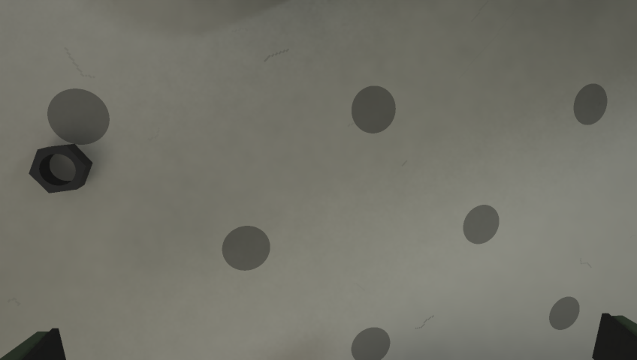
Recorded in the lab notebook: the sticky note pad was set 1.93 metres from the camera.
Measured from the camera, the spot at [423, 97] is 0.11 metres away.
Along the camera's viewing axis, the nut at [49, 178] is 0.09 metres out.
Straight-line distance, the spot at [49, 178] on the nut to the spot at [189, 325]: 0.05 metres.
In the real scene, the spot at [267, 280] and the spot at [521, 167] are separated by 0.08 metres, point to point.
